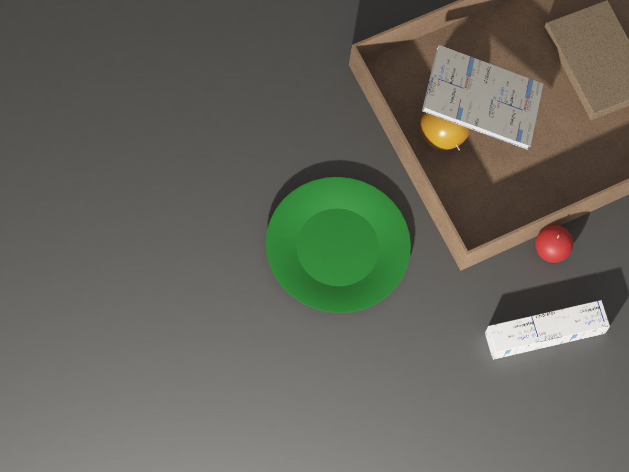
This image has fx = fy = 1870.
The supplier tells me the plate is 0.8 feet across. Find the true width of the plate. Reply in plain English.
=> 0.8 feet wide.
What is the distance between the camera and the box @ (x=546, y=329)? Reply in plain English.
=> Depth: 10.2 feet.
